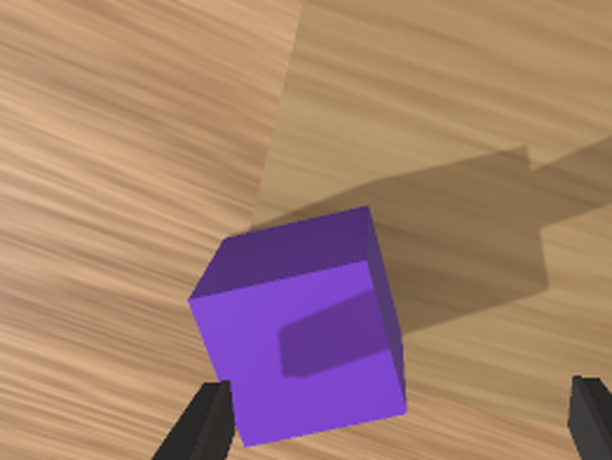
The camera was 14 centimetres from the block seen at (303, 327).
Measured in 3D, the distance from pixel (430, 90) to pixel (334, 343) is 6 centimetres.
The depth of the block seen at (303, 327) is 14 centimetres.
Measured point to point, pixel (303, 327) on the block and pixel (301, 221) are 4 centimetres apart.
